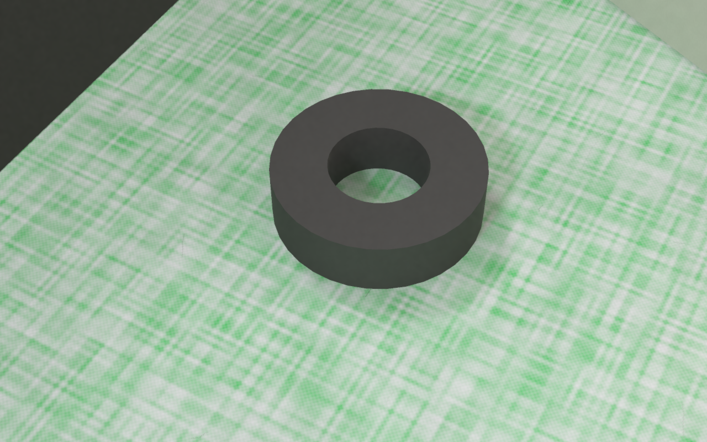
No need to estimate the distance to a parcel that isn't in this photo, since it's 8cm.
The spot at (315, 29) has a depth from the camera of 42cm.
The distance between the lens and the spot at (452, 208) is 34cm.
